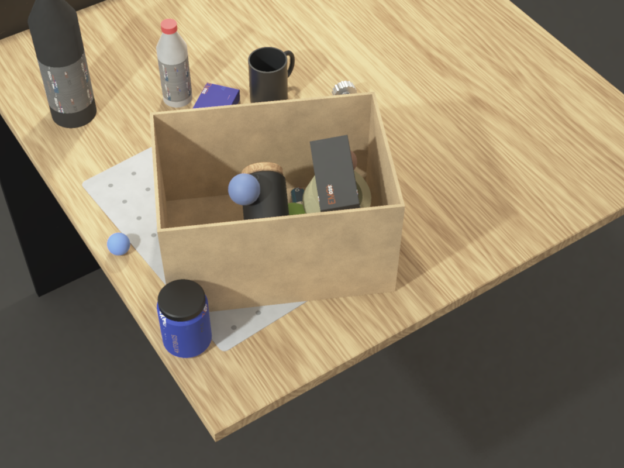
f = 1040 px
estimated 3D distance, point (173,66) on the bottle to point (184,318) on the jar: 2 feet
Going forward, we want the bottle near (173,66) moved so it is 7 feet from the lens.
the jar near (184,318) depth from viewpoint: 5 feet
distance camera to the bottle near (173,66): 6 feet
